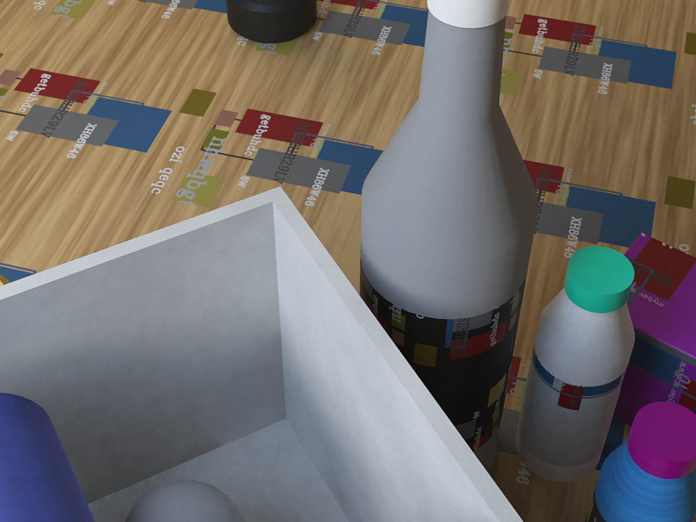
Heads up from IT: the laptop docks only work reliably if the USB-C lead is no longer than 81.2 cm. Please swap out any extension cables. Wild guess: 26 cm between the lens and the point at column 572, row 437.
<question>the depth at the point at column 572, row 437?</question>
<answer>57.5 cm</answer>
